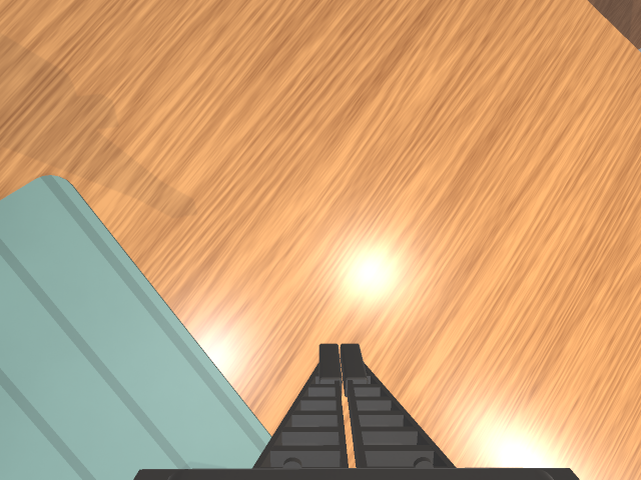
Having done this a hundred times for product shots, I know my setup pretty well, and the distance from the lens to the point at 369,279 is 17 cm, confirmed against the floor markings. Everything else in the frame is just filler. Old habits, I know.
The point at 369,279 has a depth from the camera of 17 cm.
